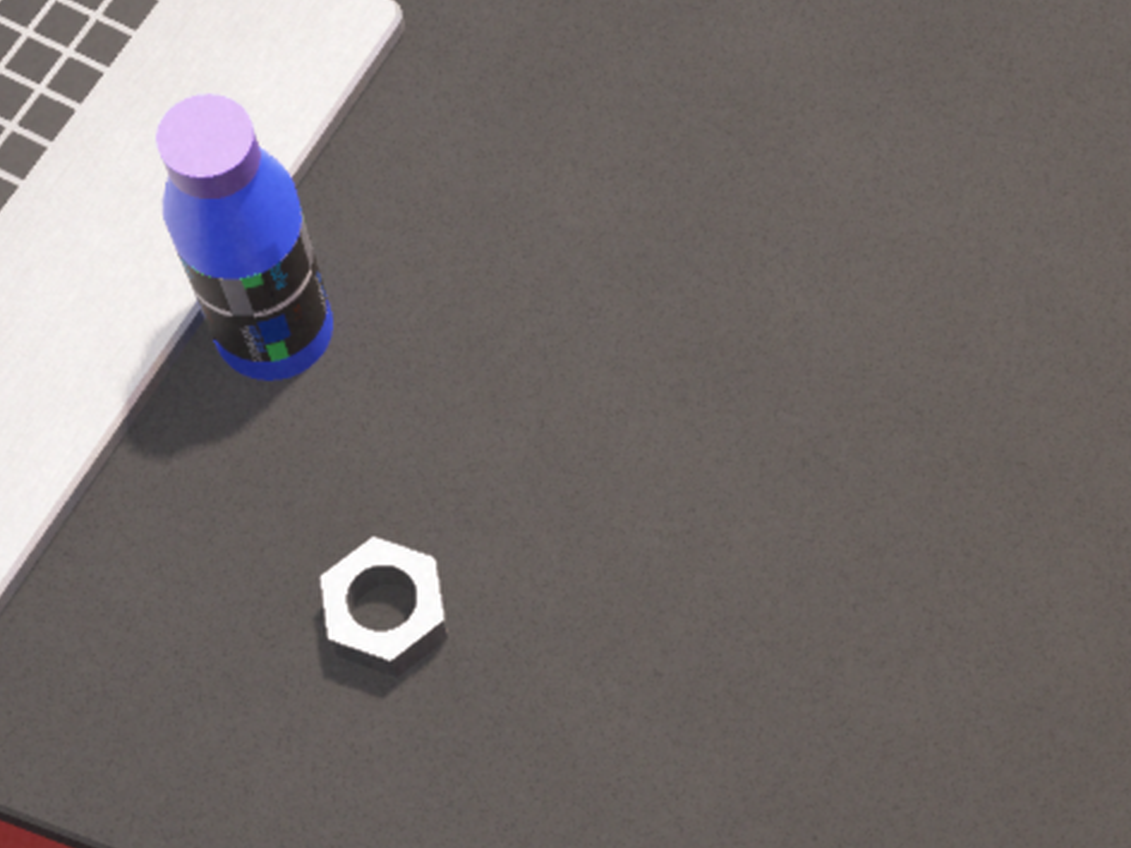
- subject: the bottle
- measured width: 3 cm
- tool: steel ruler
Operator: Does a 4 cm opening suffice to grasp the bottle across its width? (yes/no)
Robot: yes
